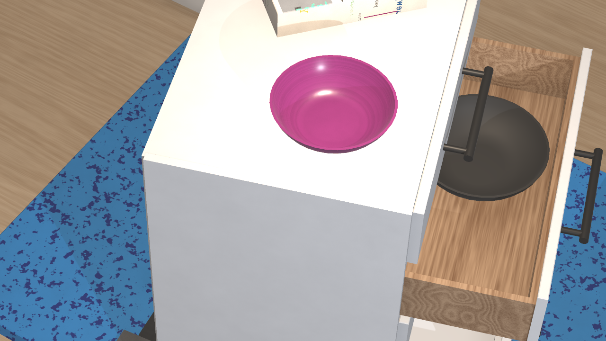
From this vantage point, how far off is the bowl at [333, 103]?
1.74 metres
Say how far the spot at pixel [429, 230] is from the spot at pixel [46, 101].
1.77 metres
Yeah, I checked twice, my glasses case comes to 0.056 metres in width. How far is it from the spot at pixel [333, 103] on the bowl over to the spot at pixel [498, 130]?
0.32 metres
